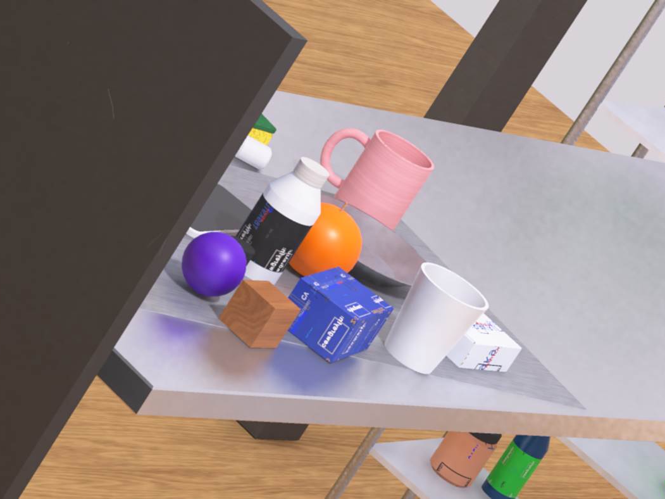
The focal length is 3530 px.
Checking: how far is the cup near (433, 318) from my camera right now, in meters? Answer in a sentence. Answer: Seen from the camera, the cup near (433, 318) lies at a depth of 3.21 metres.
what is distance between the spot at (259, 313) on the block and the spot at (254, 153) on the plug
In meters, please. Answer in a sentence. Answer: Measured in 3D, the distance from the spot at (259, 313) on the block to the spot at (254, 153) on the plug is 0.47 metres.
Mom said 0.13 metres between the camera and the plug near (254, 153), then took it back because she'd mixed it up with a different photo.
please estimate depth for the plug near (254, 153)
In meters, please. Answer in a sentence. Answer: In camera coordinates, the plug near (254, 153) has a depth of 3.48 metres.
